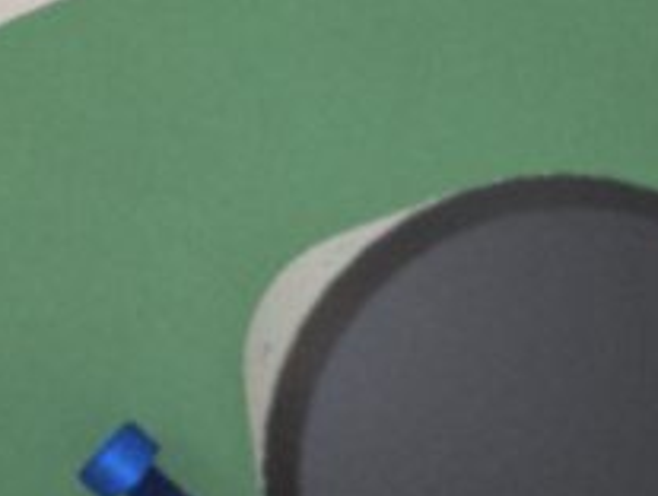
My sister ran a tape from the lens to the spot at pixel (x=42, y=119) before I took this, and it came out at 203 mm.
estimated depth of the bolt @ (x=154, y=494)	190 mm
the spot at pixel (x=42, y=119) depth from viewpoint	203 mm
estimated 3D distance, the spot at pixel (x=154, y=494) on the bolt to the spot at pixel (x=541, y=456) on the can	118 mm
